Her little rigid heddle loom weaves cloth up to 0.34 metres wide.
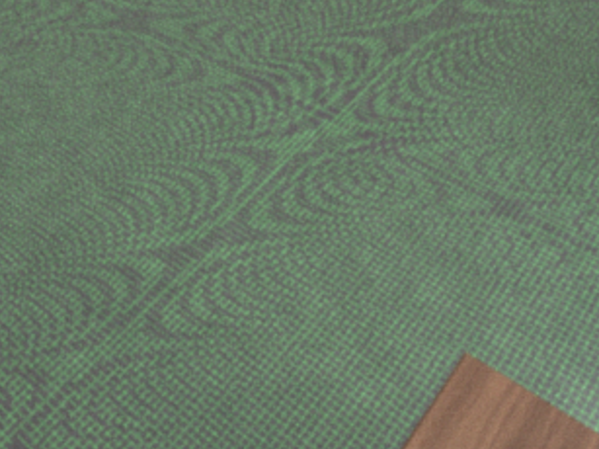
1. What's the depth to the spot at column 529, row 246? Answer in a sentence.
The distance from the camera to the spot at column 529, row 246 is 1.37 metres.
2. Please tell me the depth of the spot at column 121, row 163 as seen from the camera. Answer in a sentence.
The camera sees the spot at column 121, row 163 at a depth of 1.46 metres.
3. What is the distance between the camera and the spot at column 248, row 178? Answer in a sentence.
The spot at column 248, row 178 is at a depth of 1.44 metres.
